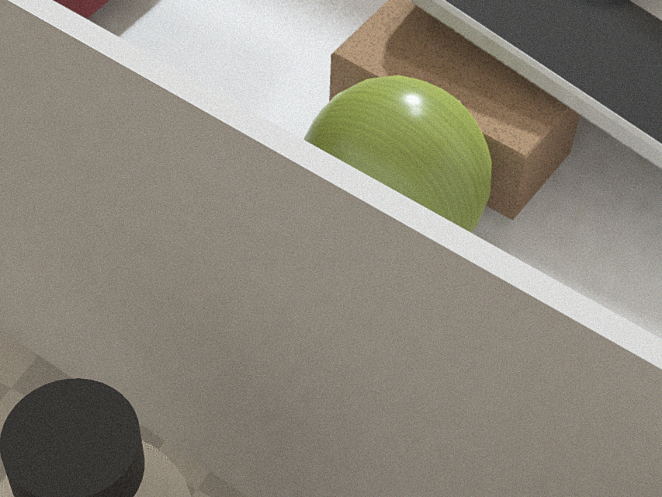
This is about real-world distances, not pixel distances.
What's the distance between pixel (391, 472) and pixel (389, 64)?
About 183 millimetres, straight-line.
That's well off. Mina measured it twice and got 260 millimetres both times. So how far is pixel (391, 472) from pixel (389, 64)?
From what you told me, 260 millimetres.
